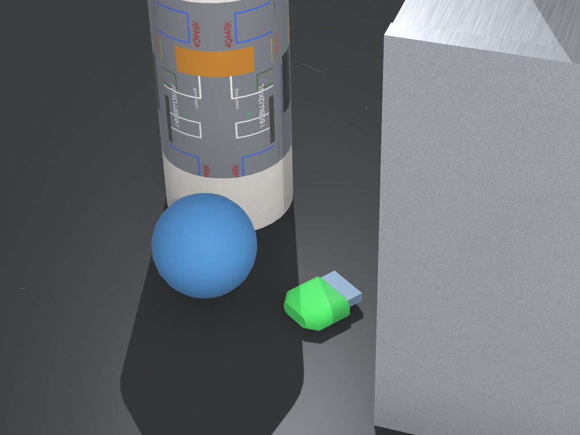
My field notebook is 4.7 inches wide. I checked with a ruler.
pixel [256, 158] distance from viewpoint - 29.2 inches
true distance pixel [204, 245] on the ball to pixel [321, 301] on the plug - 2.7 inches
